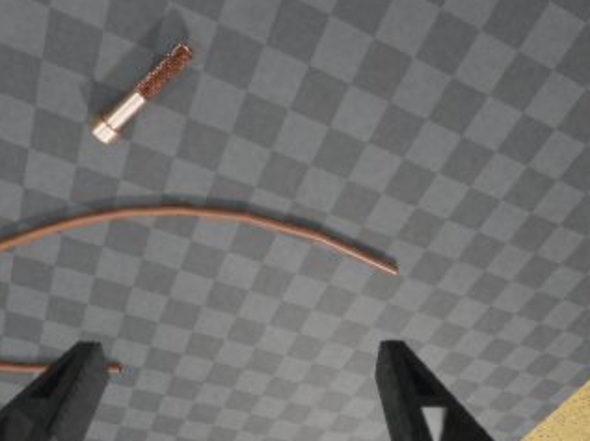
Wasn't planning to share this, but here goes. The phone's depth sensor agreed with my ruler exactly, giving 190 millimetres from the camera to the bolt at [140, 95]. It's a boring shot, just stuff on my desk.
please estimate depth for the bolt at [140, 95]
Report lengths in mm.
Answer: 190 millimetres
